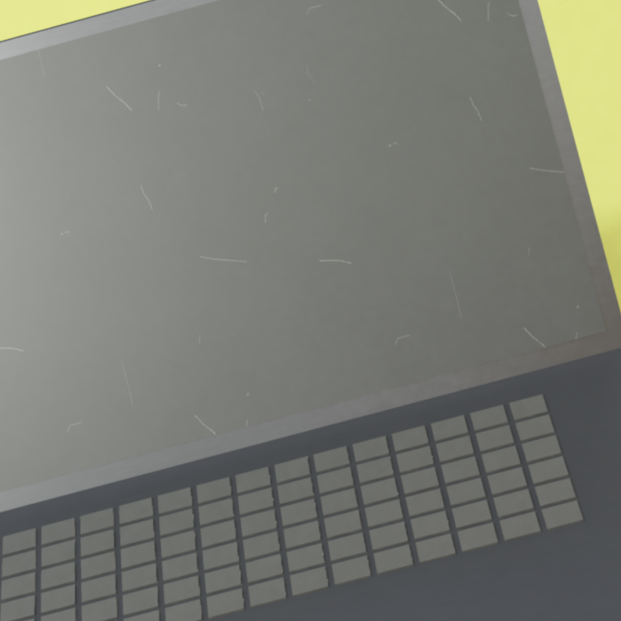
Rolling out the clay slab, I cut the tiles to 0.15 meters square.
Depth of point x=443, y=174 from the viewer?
Approximately 1.29 meters
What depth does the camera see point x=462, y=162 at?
Approximately 1.29 meters
